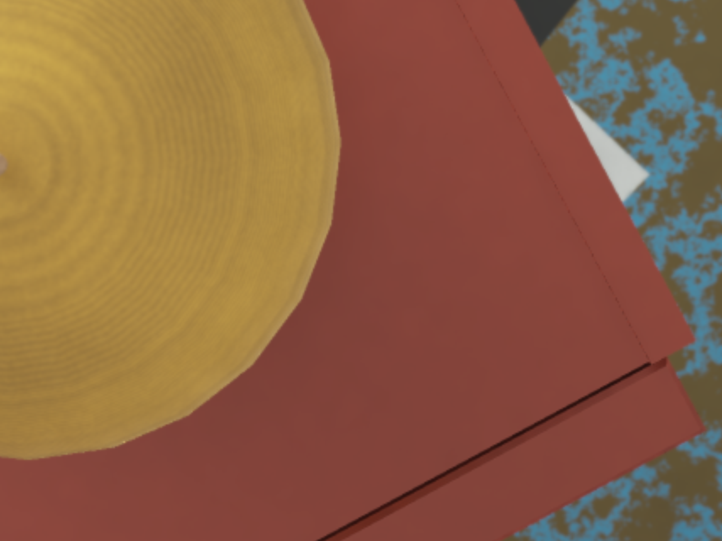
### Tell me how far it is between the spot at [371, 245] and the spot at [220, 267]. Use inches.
2.9 inches

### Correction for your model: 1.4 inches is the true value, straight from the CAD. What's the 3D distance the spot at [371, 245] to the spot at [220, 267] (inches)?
1.4 inches

